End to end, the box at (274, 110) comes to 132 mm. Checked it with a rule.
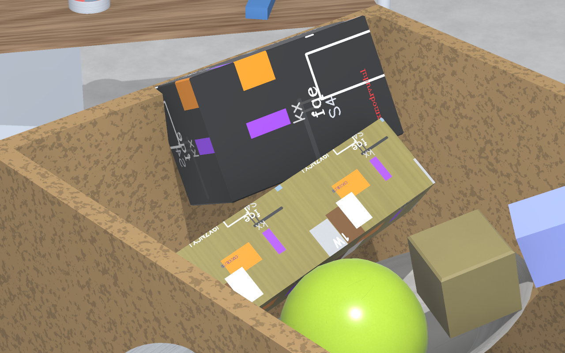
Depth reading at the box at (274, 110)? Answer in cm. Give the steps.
Actual size ≈ 13.2 cm (from the question)
Opposite edges: (172, 152), (384, 75)
Size in the image = √((384 − 172)² + (152 − 75)²) = 226 px
Focal length ≈ 1620 px
Distance from the camera = focal length × actual size / size in the image = 1620 × 13.2 / 226 = 94.6 cm
